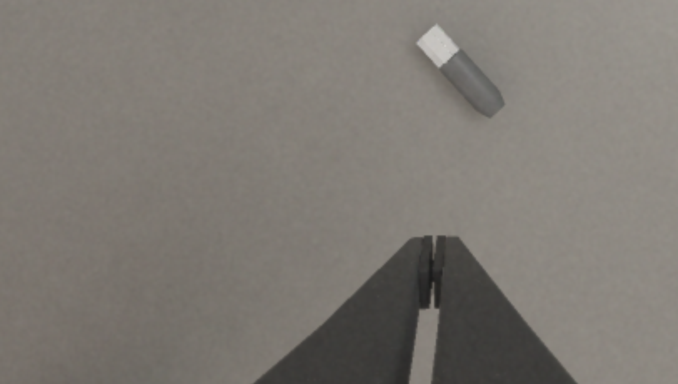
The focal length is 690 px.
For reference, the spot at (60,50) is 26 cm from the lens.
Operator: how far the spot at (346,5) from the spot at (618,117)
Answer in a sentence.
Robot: I get 9.9 cm.
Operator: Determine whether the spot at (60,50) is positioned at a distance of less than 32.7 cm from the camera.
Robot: yes
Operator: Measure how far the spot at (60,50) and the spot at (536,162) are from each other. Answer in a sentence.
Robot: I get 17 cm.
